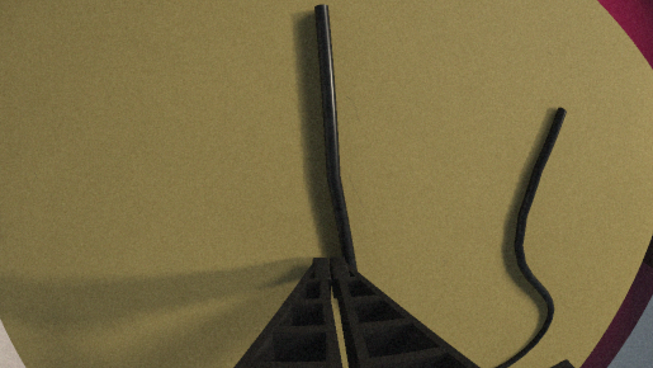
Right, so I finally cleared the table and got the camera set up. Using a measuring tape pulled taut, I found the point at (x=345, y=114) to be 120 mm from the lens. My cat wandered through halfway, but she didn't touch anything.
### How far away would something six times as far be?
720 mm.

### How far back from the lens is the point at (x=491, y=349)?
About 169 mm.

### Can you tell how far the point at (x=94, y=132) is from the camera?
About 111 mm.

